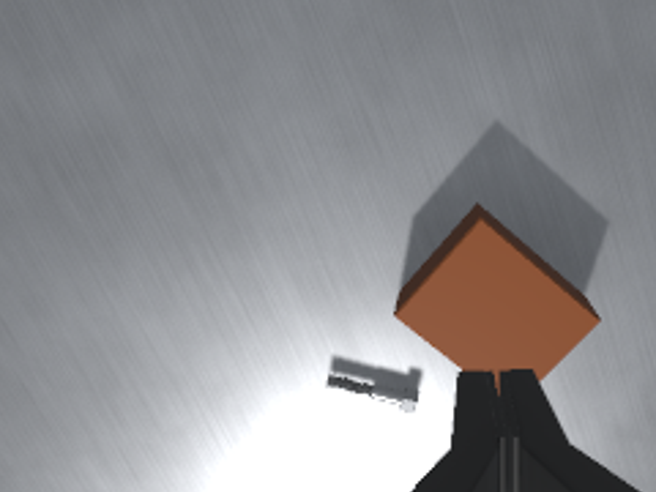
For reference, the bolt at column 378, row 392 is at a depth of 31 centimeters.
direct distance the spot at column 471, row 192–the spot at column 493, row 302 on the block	5.6 centimeters
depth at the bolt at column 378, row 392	31 centimeters
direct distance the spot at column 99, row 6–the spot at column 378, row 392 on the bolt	21.5 centimeters
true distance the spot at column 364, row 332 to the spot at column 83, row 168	15.2 centimeters
